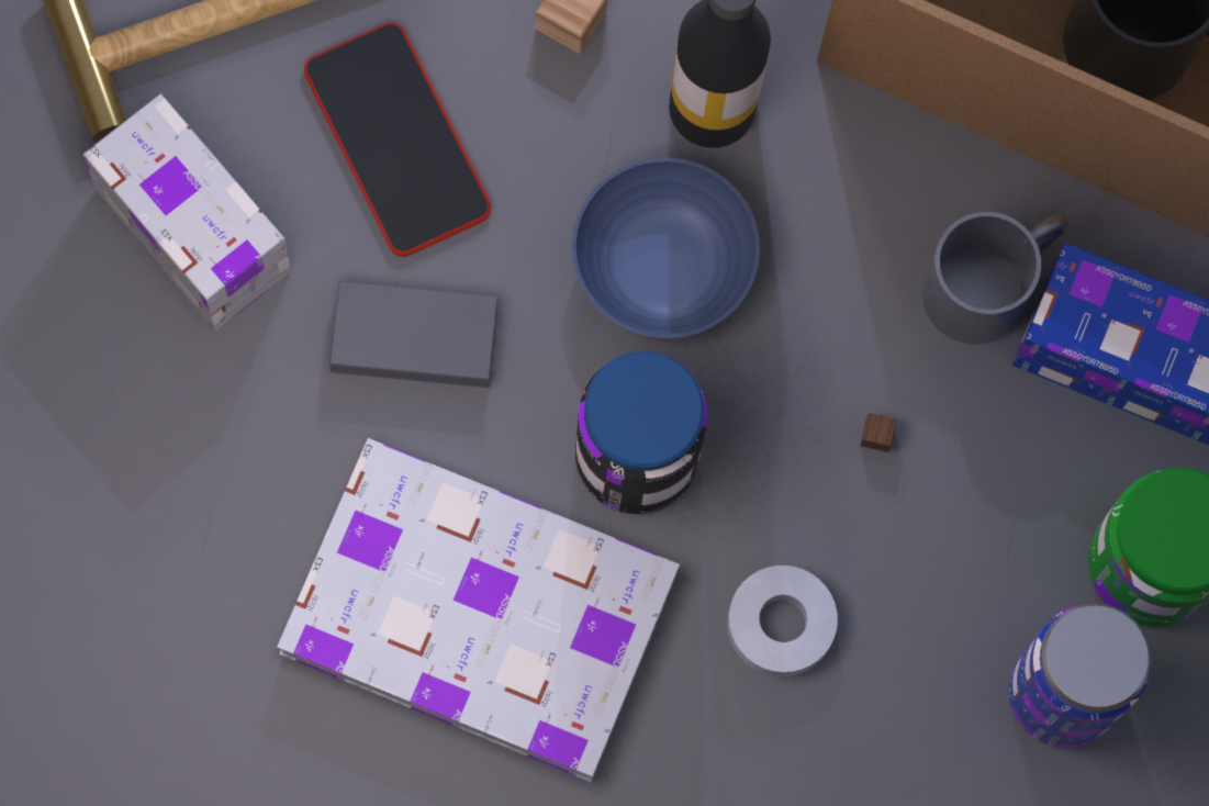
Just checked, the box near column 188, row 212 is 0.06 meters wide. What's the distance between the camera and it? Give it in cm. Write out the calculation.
Physical size ~ 6.0 cm (as stated)
Edges: (145, 248), (230, 176)
Size in pixels = sqrt((230 - 145)**2 + (248 - 176)**2) = 111 px
Focal length ~ 3730 px
Distance from the camera = focal length * physical size / size in pixels = 3730 * 6.0 / 111 = 201.6 cm
